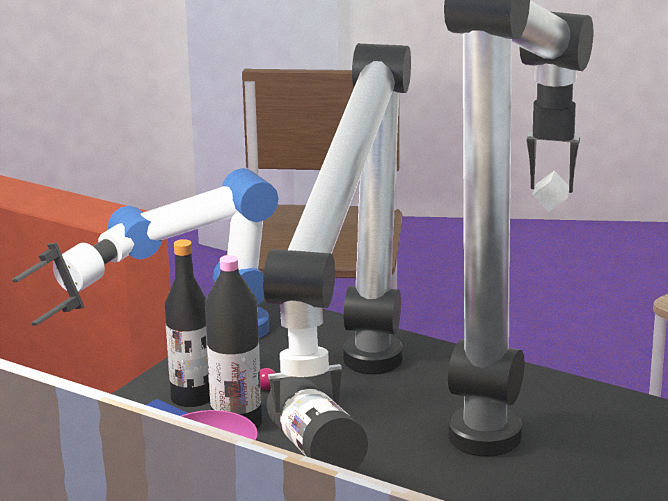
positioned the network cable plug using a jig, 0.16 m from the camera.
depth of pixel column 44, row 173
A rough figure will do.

The depth is 5.5 m.

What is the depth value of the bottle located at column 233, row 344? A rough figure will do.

Looks like 2.6 m.

